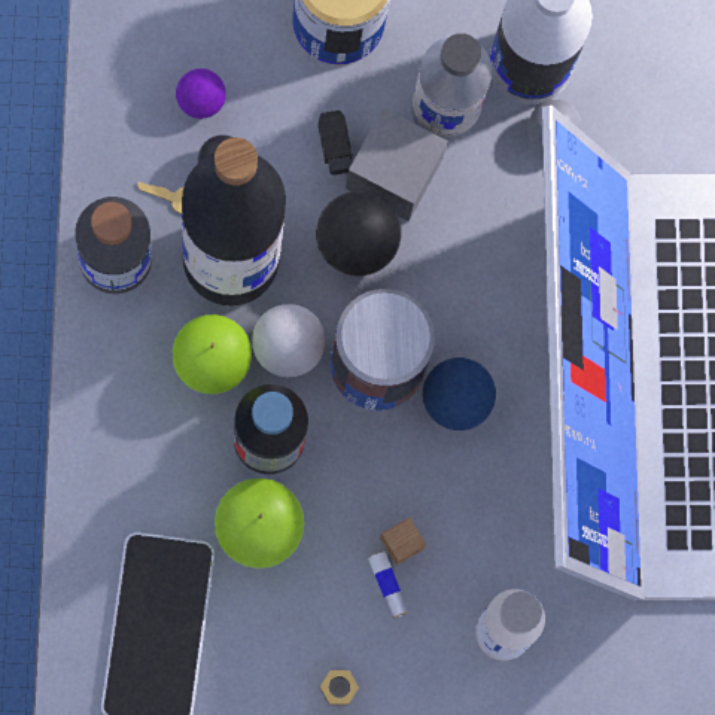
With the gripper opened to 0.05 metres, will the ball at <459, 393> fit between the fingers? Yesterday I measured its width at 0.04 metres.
yep
